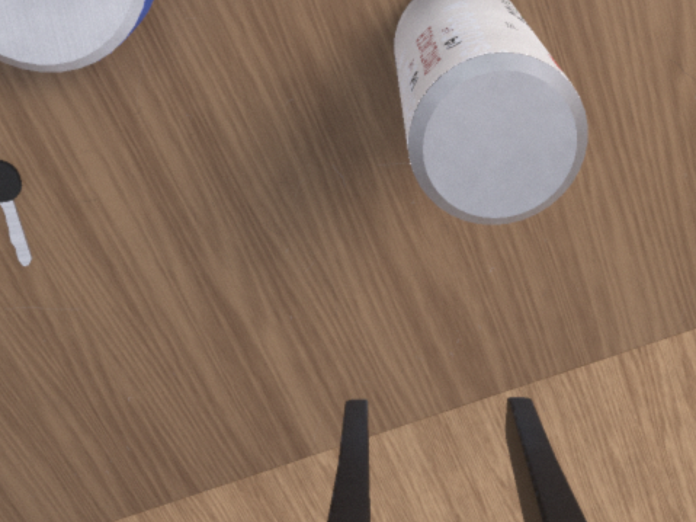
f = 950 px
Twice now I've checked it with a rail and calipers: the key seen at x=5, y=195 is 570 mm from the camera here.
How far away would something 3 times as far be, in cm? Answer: 171 centimetres
